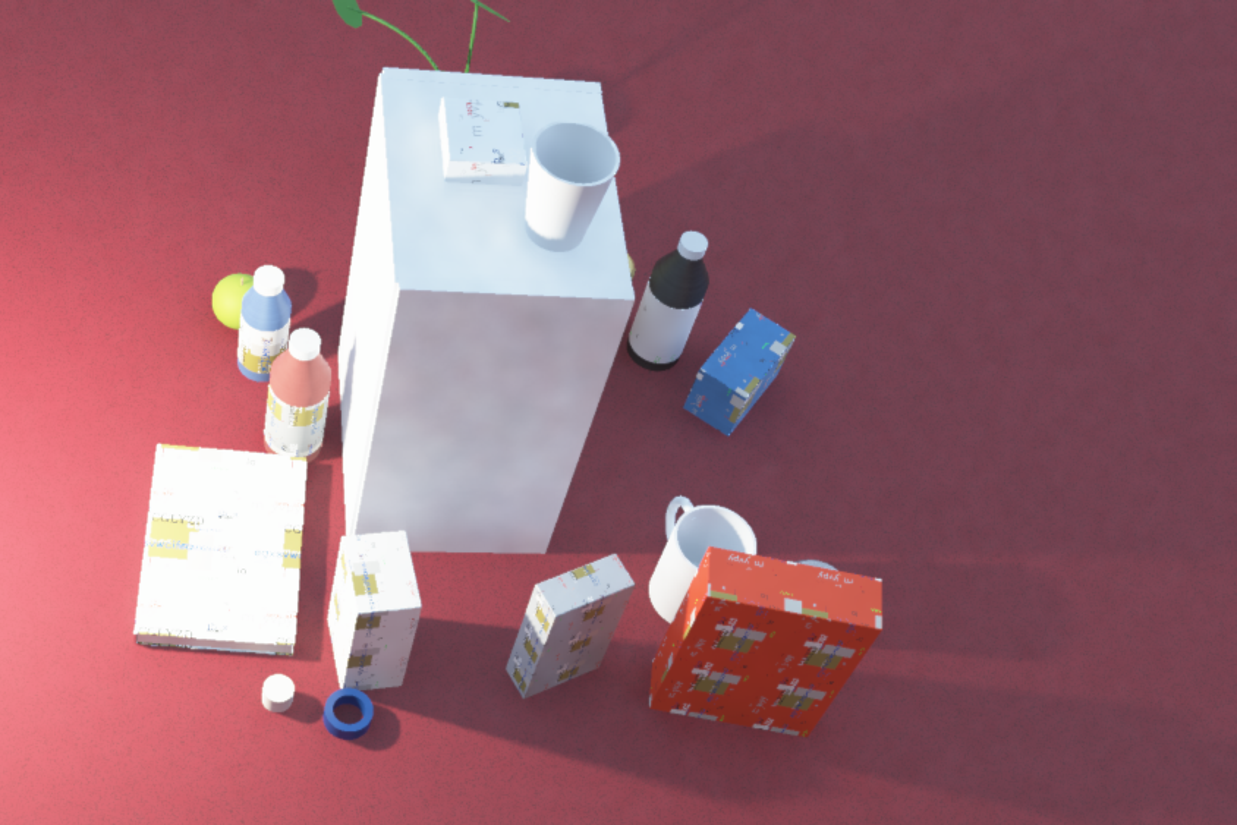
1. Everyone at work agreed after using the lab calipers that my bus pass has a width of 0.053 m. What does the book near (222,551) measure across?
0.15 m
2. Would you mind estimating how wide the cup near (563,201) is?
0.07 m
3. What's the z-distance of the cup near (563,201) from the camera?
1.51 m
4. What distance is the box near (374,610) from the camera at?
1.64 m
